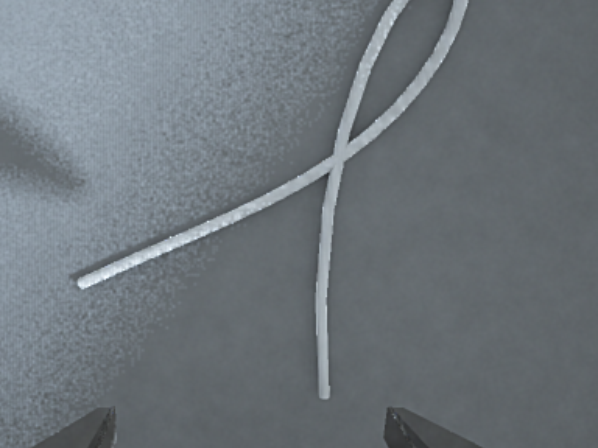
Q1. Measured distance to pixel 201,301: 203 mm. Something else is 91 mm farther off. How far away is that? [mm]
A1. 294 mm

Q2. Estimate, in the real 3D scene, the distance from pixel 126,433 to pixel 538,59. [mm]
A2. 296 mm

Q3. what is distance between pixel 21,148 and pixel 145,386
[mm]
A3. 144 mm

